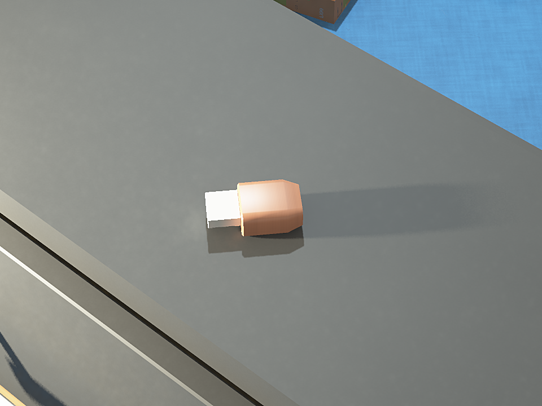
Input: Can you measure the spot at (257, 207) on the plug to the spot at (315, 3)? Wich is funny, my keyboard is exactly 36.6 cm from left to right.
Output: Approximately 58 cm.
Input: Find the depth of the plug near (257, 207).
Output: Approximately 50.5 cm.
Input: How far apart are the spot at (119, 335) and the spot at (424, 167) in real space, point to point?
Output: Approximately 13.8 cm.
